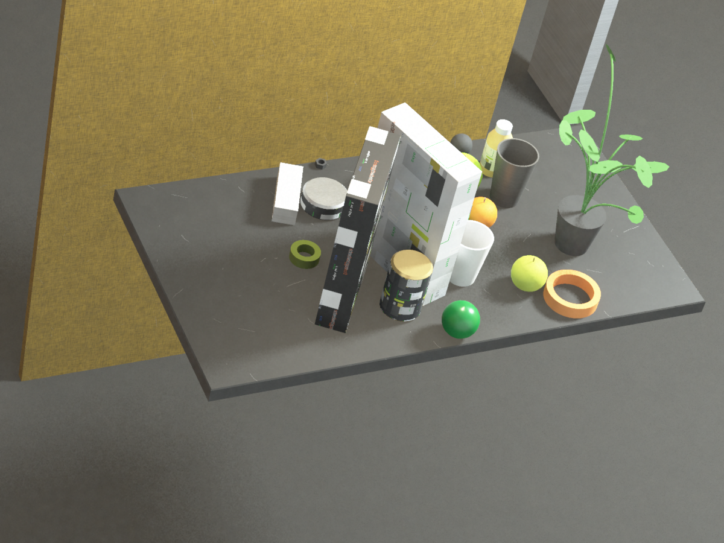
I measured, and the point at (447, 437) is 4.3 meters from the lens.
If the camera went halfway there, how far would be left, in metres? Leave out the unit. 2.15
